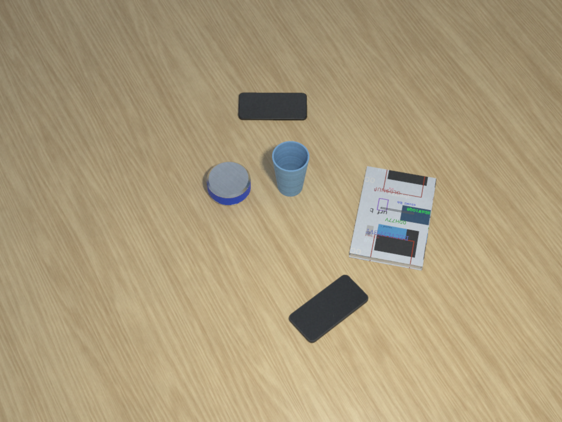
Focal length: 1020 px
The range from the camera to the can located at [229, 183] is 2 m.
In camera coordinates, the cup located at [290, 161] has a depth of 2 m.
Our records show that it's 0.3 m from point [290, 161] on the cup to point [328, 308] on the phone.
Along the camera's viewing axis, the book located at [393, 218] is 1.9 m out.
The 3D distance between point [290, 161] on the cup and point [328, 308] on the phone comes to 0.3 m.
